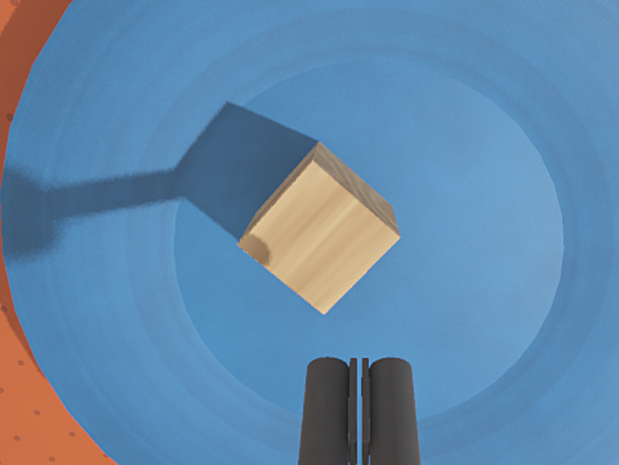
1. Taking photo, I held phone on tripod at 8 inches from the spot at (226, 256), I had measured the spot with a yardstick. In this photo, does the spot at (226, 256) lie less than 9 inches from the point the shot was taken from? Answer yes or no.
yes
